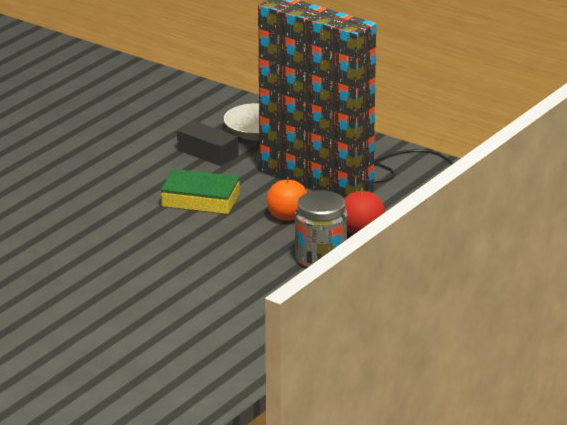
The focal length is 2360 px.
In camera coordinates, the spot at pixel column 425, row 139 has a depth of 544 cm.
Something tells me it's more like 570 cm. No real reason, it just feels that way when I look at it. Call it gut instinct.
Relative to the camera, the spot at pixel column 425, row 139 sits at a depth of 544 cm.
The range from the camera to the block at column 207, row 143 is 380 cm.
